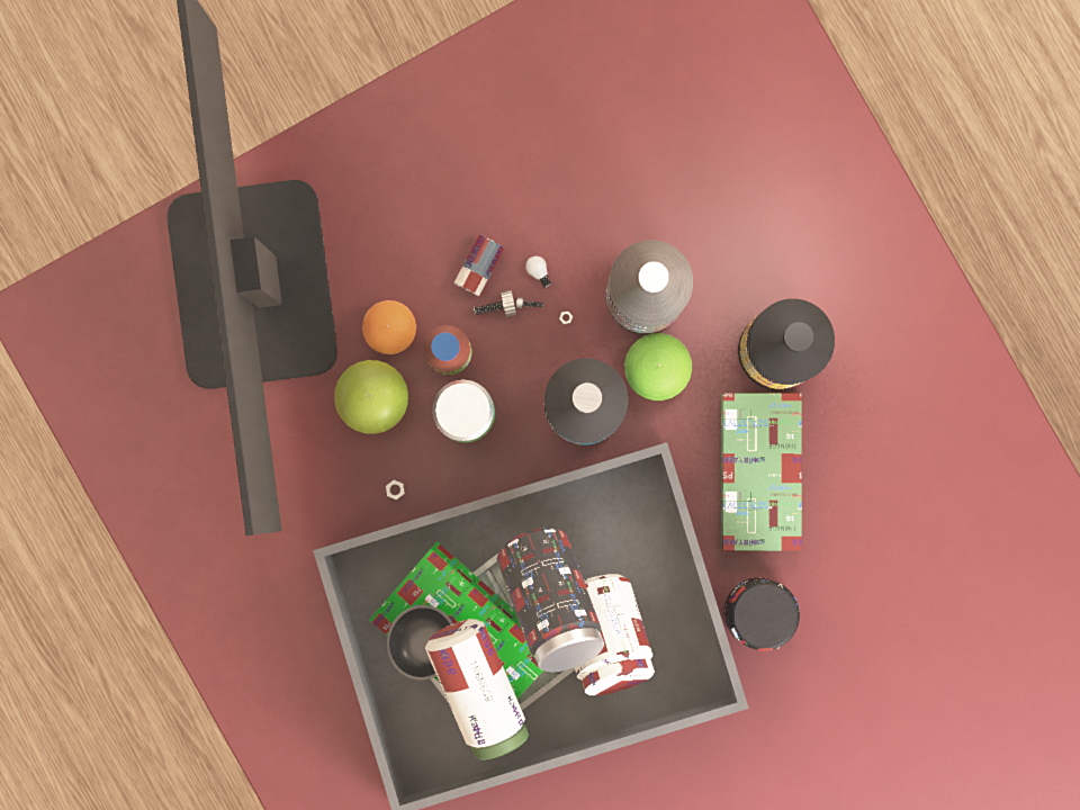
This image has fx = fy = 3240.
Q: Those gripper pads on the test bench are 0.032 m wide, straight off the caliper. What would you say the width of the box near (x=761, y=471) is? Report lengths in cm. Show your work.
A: Depth ≈ 358.2 cm
Opposite edges: (721, 471), (800, 471)
Span in pixels = 800 - 721 = 79 px
Actual span = depth × span in pixels / focal length = 358.2 × 79 / 3240 = 8.7 cm
